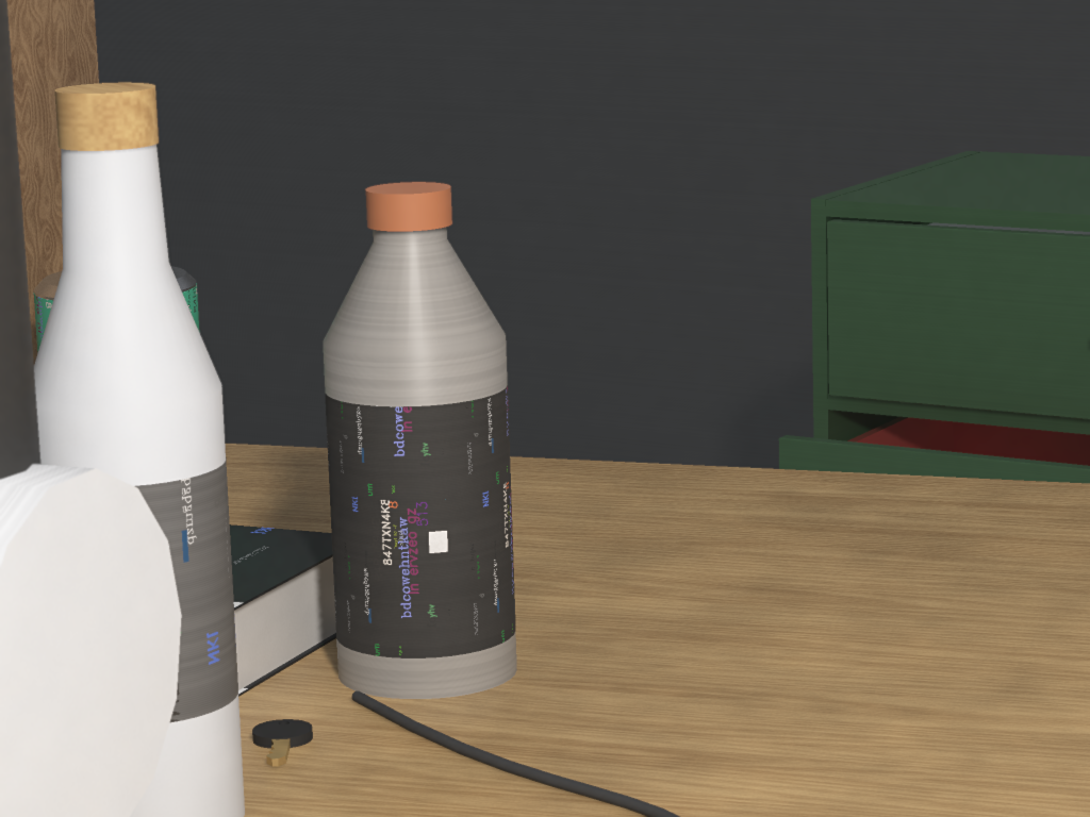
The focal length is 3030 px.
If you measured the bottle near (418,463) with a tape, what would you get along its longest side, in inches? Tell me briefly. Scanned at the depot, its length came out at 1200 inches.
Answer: I think there's been a mix-up: it looks like 7.2 inches, not 1200 inches.
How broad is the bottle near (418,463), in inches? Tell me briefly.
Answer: About 2.5 inches across.
